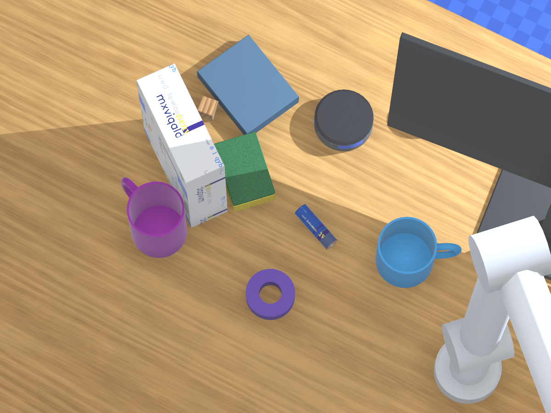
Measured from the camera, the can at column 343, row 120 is 3.33 m away.
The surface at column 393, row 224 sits 3.25 m from the camera.
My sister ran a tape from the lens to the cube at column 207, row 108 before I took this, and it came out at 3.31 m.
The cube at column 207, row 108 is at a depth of 3.31 m.
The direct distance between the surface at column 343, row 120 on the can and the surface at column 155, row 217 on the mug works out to 0.3 m.
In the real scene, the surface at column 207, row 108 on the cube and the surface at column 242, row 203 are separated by 0.15 m, point to point.
